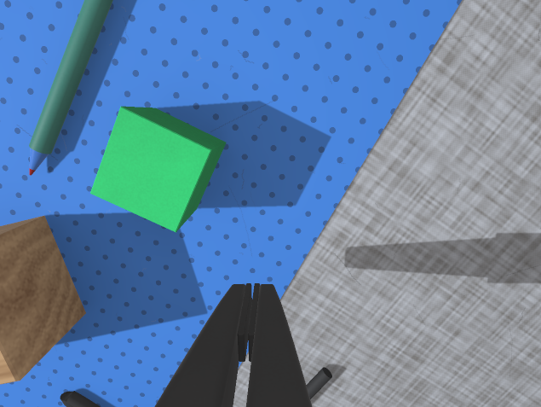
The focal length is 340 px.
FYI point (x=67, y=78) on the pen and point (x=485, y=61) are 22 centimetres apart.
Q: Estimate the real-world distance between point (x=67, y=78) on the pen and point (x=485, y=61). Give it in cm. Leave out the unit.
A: 22
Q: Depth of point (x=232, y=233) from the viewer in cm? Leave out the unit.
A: 20.9
